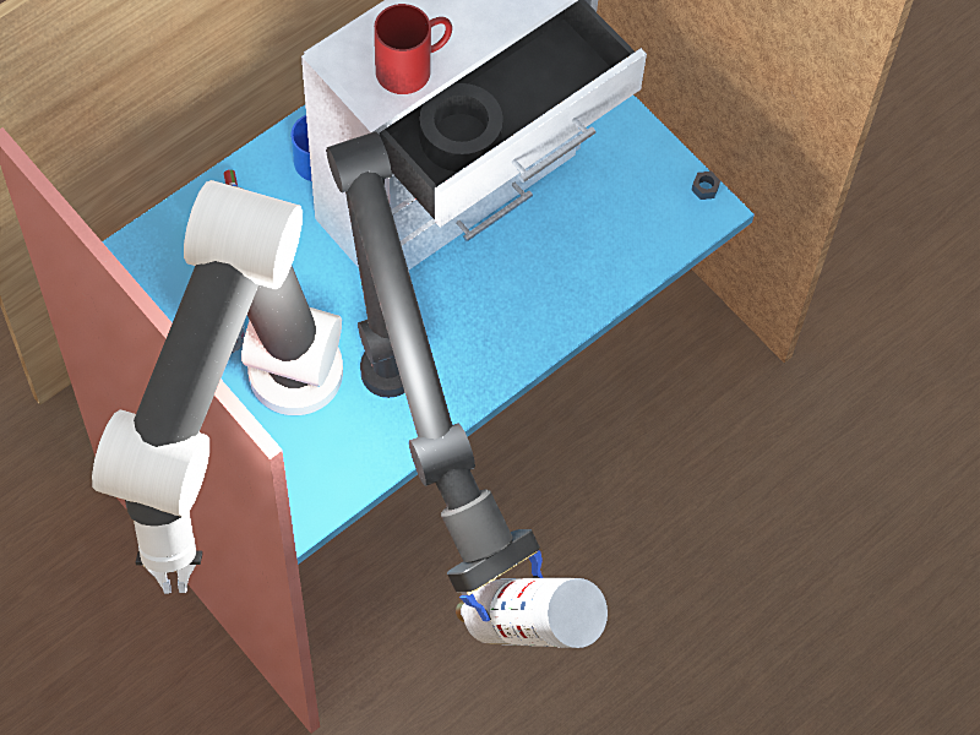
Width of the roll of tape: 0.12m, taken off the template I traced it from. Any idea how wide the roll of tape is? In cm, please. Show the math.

Physical span ~ 12.0 cm, as given
No estimate is needed, so the answer is 12.0 cm.
